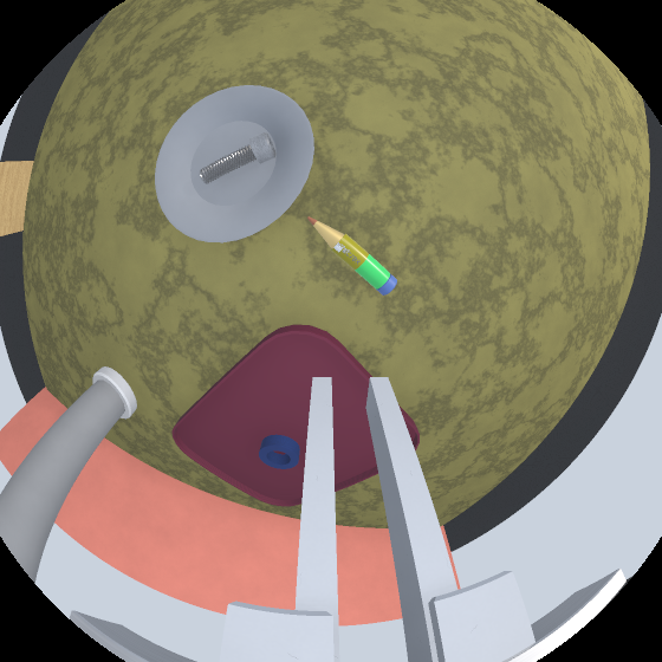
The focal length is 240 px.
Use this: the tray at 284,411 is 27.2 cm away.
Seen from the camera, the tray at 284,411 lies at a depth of 27.2 cm.
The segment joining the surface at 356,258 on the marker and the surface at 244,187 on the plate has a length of 11.7 cm.
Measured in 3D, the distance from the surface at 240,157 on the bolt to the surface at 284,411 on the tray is 26.4 cm.
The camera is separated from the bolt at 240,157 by 14.9 cm.
